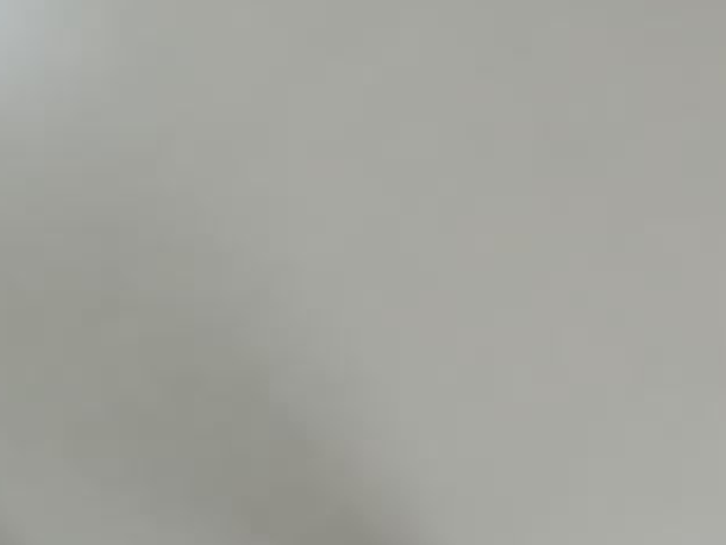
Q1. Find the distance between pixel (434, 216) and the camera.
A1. Approximately 14.7 centimetres.

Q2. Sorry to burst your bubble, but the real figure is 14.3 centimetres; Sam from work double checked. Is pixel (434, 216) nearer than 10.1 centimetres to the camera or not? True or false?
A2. False

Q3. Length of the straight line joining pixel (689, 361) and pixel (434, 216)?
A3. It comes to 6.9 centimetres.

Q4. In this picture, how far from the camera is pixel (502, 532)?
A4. The camera is 13.3 centimetres from pixel (502, 532).

